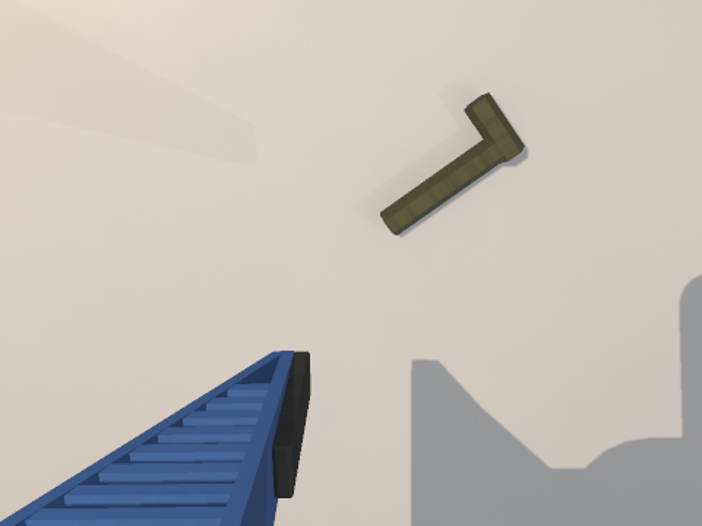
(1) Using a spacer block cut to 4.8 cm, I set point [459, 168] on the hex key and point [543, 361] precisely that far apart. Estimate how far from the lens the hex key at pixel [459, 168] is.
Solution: 16.2 cm
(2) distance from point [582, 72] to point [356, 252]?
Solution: 5.8 cm
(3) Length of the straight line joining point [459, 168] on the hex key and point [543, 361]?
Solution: 4.8 cm
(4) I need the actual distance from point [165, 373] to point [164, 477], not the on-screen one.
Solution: 10 cm
